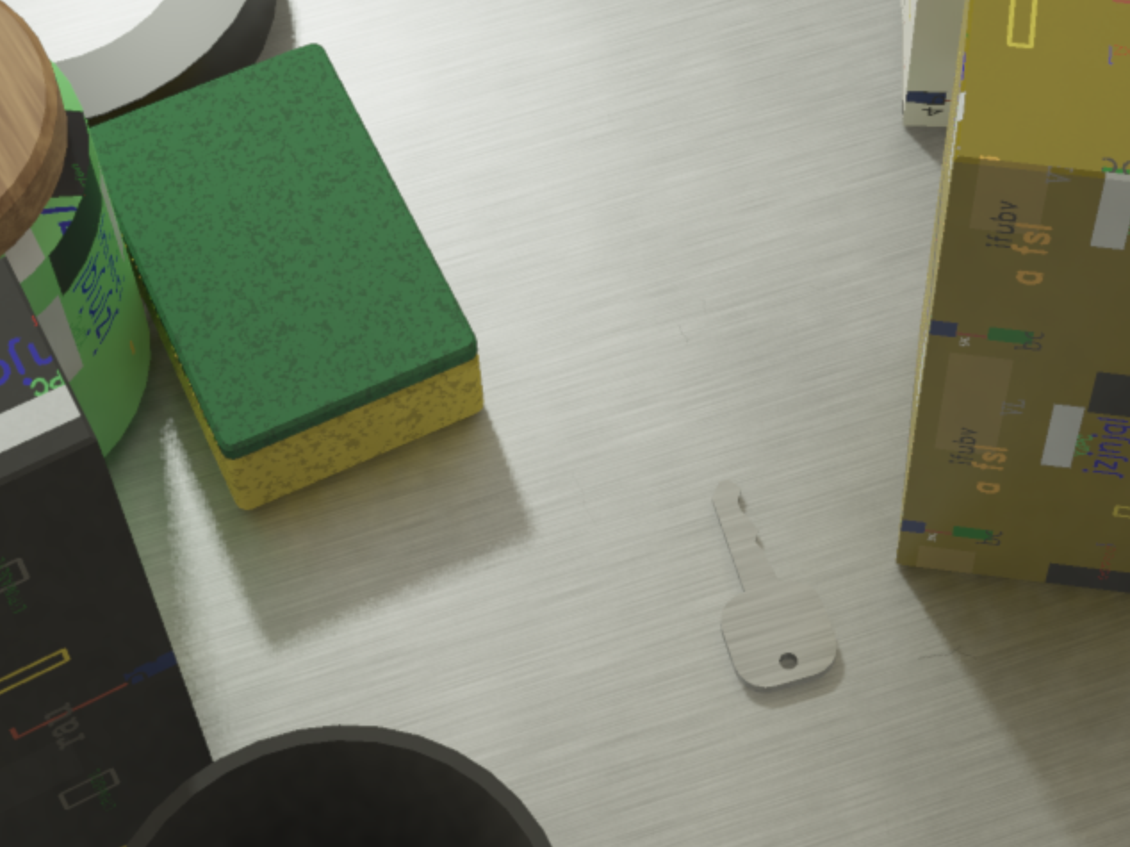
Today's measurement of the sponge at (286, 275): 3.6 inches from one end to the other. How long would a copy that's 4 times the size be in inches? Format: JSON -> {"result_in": 14.4}
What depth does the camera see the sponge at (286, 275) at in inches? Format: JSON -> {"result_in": 23.6}
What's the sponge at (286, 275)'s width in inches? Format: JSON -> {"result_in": 2.3}
